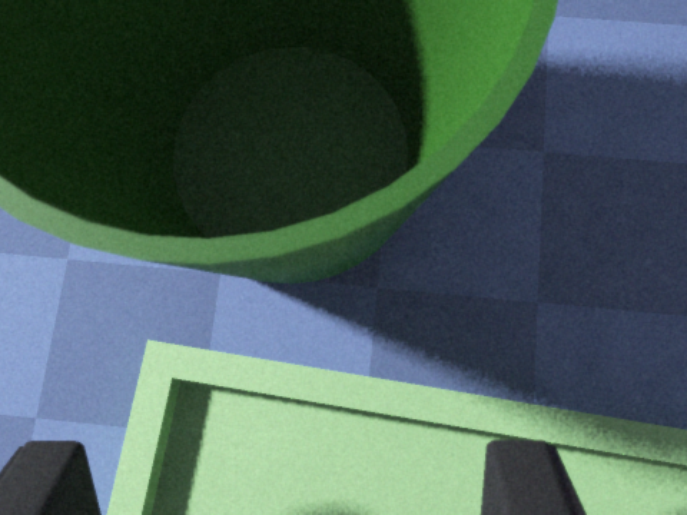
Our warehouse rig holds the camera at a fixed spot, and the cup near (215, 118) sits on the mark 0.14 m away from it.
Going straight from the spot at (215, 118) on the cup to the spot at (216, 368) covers 0.052 m.
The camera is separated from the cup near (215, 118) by 0.14 m.
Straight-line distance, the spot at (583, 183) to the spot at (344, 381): 0.063 m.
